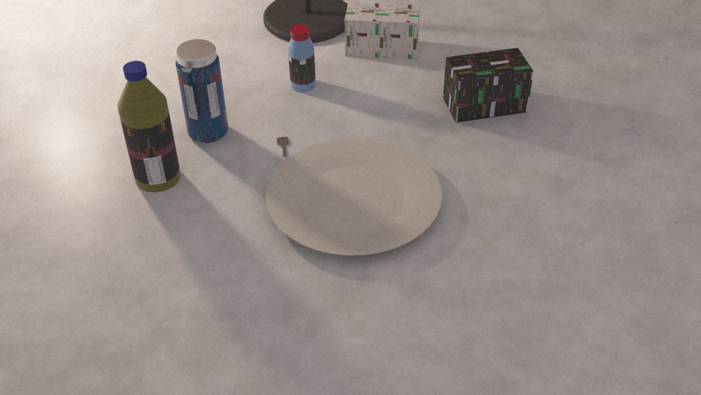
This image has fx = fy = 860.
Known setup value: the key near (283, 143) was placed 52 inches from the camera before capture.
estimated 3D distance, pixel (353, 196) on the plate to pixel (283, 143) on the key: 6.4 inches.
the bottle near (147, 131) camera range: 46.2 inches.
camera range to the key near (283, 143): 52 inches.
